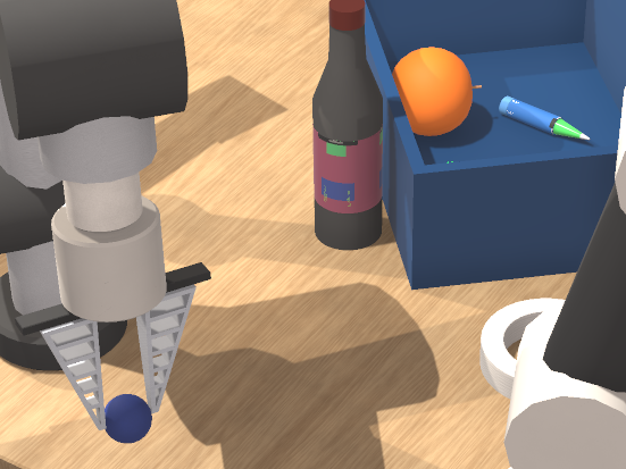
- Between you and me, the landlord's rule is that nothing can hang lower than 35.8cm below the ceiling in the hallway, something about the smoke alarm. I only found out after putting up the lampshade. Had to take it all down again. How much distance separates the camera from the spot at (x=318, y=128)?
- Roughly 168.7cm
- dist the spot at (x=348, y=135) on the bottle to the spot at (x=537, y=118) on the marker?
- Roughly 27.6cm
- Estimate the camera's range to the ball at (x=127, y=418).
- Roughly 125.9cm
